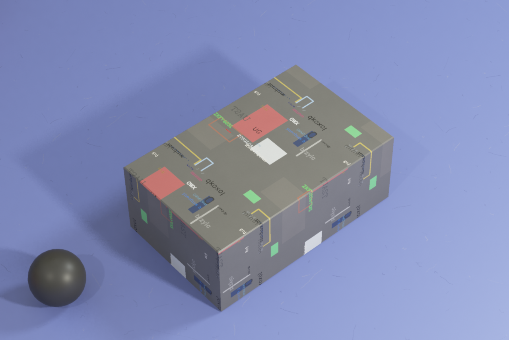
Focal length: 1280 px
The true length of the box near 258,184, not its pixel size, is 0.18 metres.
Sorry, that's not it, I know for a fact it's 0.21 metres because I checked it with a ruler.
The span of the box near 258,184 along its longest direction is 0.21 metres.
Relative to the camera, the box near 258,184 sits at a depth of 1.04 metres.
